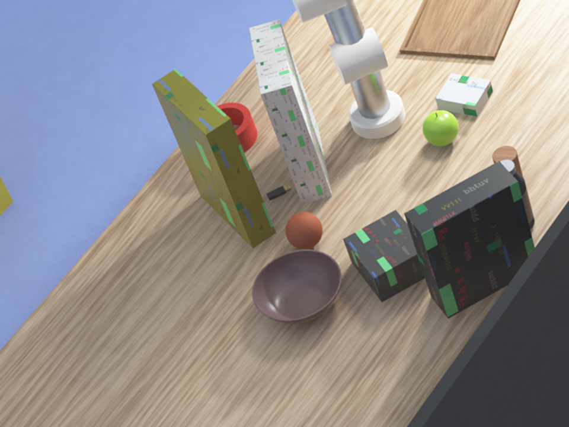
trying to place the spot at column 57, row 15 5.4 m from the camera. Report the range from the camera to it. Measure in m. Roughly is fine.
5.2
